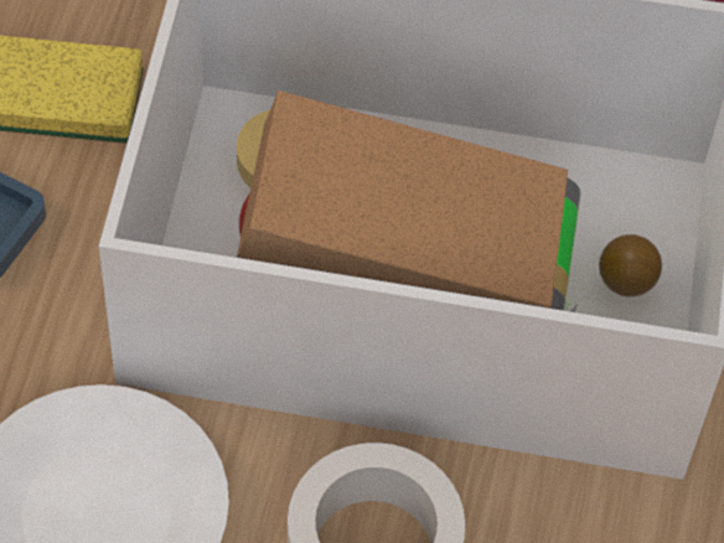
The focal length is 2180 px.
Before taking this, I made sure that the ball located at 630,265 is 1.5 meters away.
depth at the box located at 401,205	1.38 meters
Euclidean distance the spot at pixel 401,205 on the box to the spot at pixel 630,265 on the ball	0.2 meters
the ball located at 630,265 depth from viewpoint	1.5 meters
